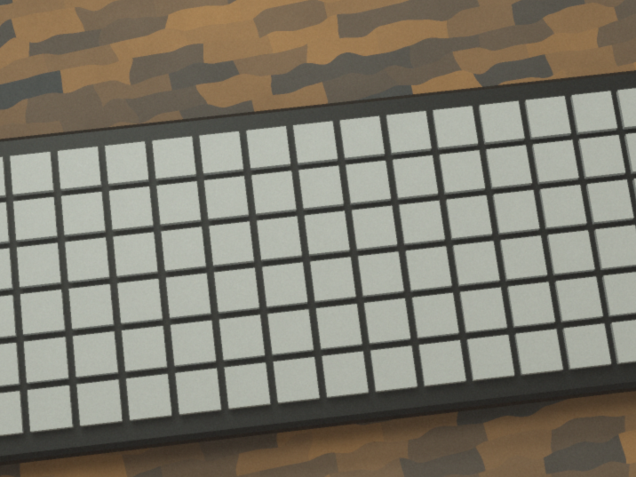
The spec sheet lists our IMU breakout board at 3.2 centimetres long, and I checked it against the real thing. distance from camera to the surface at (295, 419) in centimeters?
60.1 centimetres.
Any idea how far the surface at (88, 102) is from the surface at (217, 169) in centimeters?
6.7 centimetres.
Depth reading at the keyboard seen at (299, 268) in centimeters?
61.3 centimetres.
